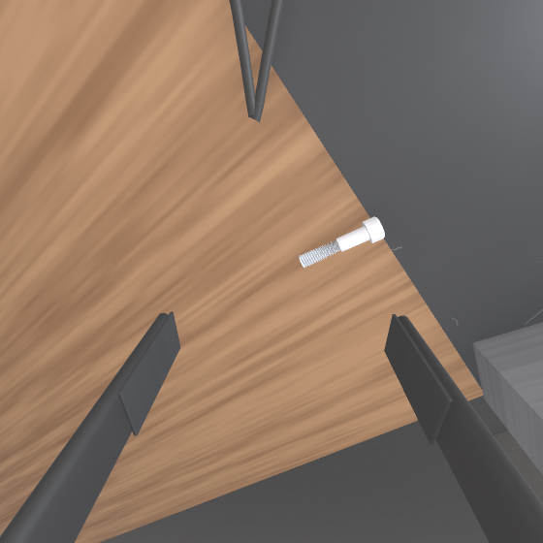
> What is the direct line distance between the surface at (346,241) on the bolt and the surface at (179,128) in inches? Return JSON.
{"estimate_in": 2.9}
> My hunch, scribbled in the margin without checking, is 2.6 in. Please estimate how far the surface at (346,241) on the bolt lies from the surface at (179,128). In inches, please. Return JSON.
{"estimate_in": 2.9}
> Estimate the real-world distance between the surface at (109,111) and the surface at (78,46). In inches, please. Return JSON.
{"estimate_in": 0.7}
